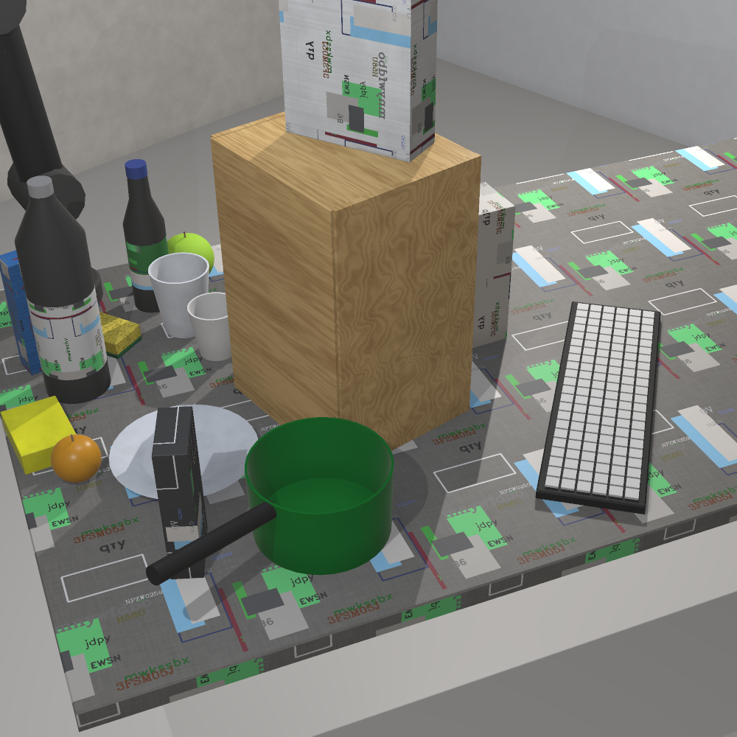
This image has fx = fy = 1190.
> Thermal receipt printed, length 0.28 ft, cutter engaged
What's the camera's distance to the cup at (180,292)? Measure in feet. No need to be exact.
5
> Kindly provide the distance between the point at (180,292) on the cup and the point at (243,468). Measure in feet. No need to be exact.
1
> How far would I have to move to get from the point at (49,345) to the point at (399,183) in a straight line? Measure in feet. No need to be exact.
2
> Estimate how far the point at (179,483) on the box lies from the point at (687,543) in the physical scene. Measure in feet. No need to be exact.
6
